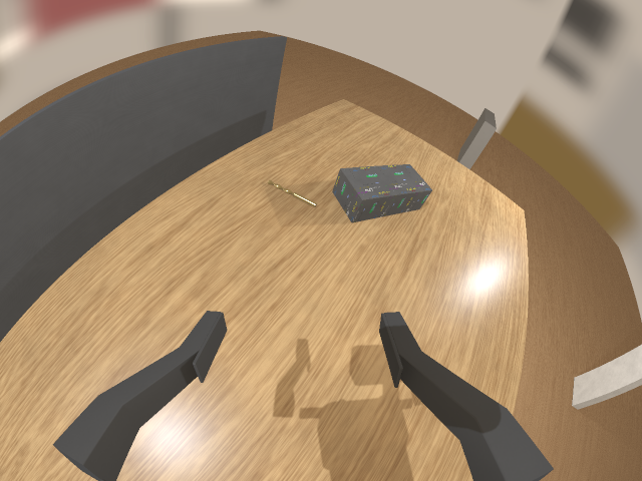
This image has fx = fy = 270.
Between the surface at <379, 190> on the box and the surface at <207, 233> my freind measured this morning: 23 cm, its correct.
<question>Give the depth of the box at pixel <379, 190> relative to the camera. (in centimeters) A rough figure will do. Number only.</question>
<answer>35</answer>
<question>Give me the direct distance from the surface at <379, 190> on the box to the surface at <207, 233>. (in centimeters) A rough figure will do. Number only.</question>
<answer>23</answer>
